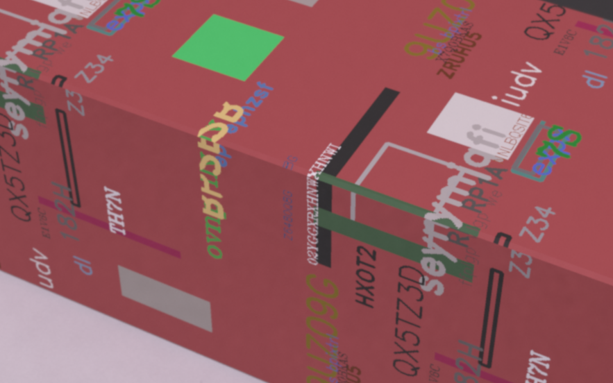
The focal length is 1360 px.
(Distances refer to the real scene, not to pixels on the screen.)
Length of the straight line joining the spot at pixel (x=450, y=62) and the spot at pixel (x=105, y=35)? 7.3 cm
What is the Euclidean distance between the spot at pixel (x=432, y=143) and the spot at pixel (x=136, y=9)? 7.5 cm
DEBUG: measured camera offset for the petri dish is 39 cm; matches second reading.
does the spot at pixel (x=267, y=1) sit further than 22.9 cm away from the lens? Yes
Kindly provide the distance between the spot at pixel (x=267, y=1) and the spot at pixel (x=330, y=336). 7.4 cm
